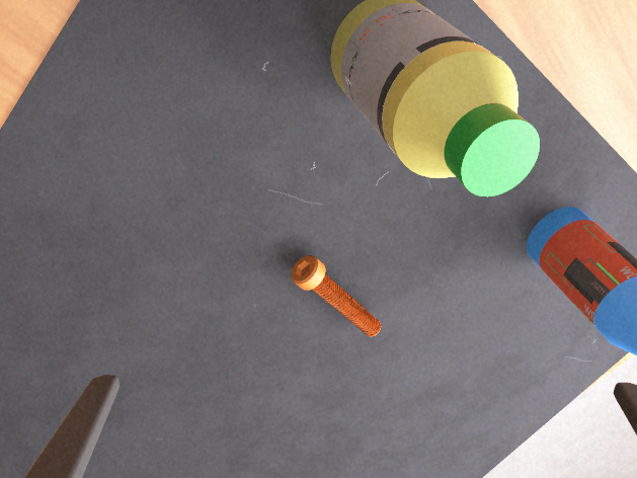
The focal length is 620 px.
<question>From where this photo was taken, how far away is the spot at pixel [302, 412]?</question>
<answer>441 mm</answer>
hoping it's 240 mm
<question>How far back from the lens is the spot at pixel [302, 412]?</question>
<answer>441 mm</answer>
